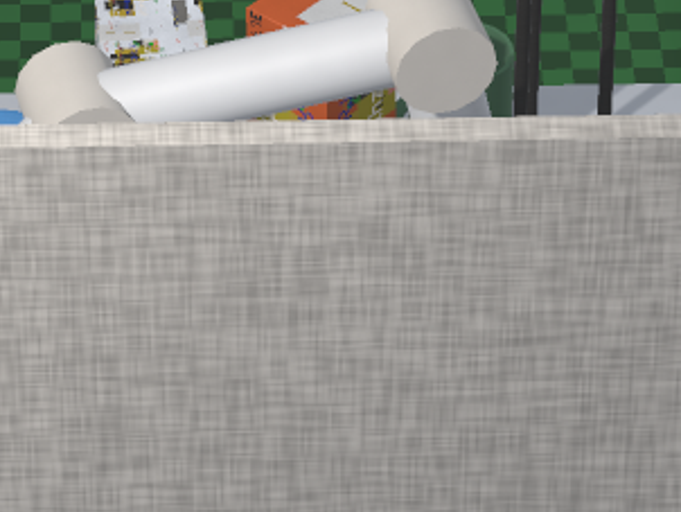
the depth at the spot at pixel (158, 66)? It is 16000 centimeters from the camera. It looks closer to 338 centimeters, so I'd double-check that 16000 centimeters.
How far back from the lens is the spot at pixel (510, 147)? The camera is 296 centimeters from the spot at pixel (510, 147).
